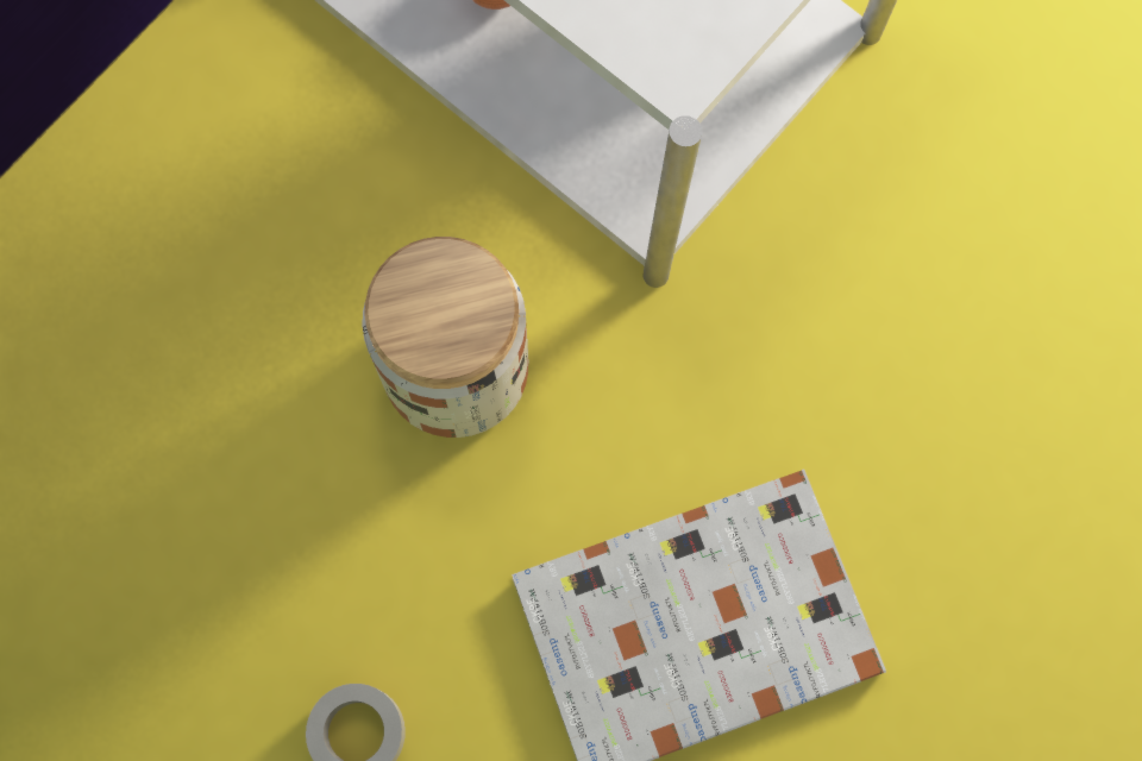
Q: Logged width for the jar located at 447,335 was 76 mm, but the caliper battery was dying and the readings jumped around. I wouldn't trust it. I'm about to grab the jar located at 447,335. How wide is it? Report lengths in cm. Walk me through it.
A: Distance from the camera: about 77.5 cm
Endpoints: (364, 337), (526, 337)
Size in pixels = 526 - 364 = 162 px
Focal length: about 1560 px
Real size = distance from the camera * size in pixels / focal length = 77.5 * 162 / 1560 = 8.0 cm
